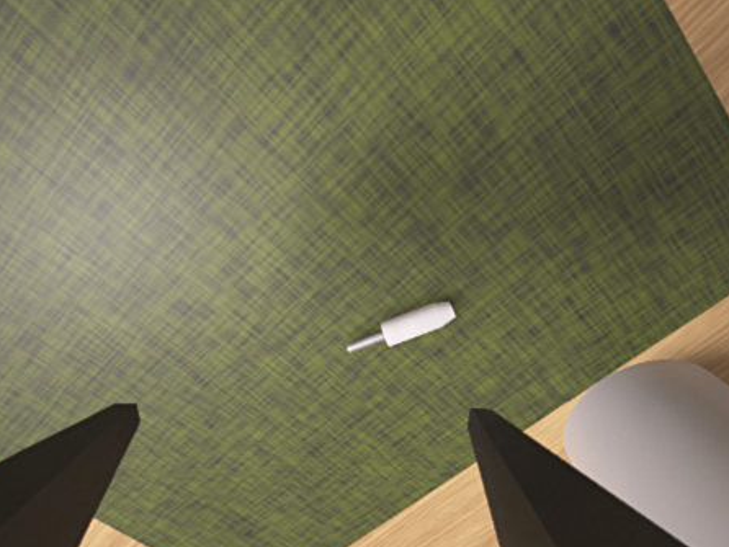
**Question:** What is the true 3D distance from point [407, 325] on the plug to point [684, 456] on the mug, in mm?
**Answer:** around 113 millimetres

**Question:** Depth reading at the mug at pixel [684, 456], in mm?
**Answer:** around 155 millimetres

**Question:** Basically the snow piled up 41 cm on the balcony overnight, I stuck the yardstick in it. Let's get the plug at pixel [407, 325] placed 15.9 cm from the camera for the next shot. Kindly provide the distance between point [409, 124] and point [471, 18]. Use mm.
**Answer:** around 38 millimetres

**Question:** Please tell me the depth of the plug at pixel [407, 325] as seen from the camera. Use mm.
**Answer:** around 169 millimetres

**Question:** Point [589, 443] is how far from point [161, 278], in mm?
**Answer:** around 206 millimetres

